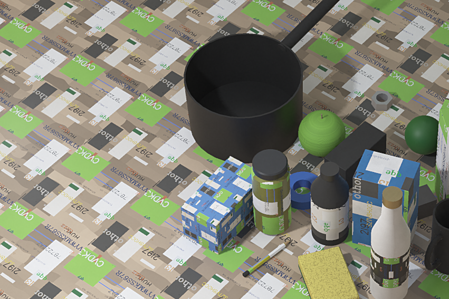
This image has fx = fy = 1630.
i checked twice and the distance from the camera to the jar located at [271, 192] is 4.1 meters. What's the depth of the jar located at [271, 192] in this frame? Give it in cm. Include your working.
Depth ≈ 410.0 cm (given)
There's nothing to calculate: the depth is 410.0 cm.
